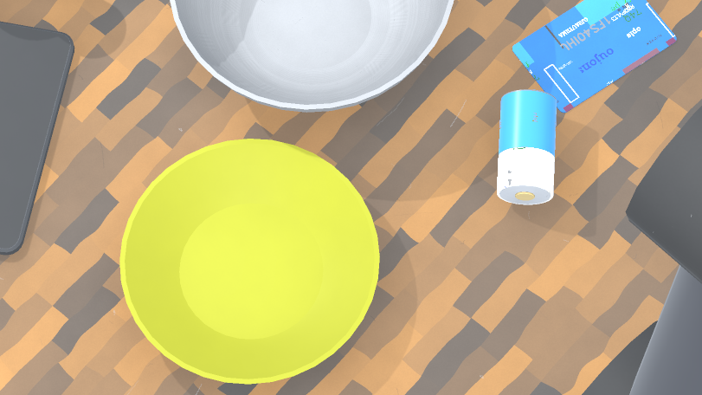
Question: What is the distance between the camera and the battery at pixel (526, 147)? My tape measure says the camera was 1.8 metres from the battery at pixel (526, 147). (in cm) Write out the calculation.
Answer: Depth ≈ 180.0 cm, as given
There's nothing to calculate: the depth is 180.0 cm.
